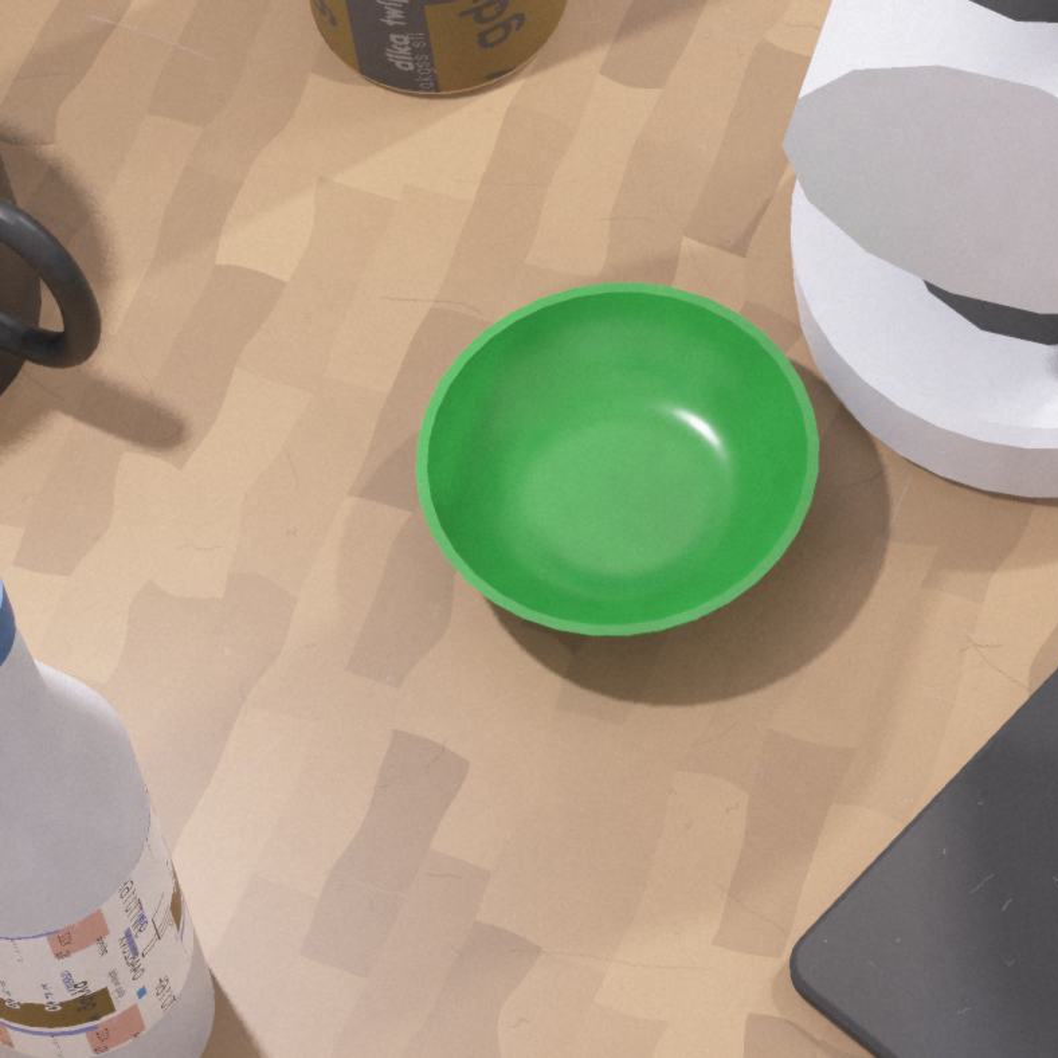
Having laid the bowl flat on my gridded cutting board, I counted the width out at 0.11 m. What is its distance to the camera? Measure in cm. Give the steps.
Physical size = 11.0 cm (your figure)
Edge pixels: (416, 459), (818, 459)
Size in the image = 818 − 416 = 402 px
Focal length ≈ 5330 px
Depth = focal length × physical size ÷ size in the image = 5330 × 11.0 ÷ 402 = 145.8 cm
